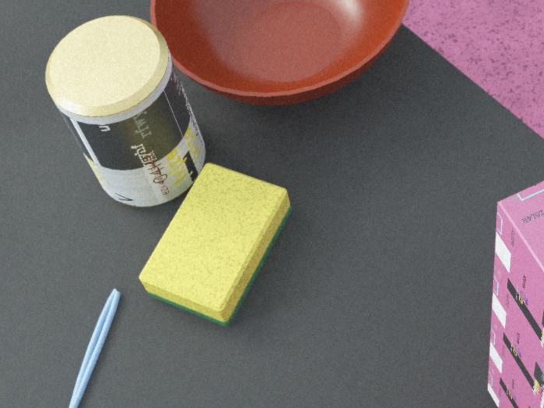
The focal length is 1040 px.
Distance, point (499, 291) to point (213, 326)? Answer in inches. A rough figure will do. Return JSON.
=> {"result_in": 9}
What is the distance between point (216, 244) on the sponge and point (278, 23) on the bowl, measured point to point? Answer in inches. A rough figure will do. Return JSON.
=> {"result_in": 7}
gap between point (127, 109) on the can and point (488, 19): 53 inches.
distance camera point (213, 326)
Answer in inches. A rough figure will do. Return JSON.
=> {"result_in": 25}
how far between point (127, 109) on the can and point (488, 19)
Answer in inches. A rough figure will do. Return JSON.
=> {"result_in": 53}
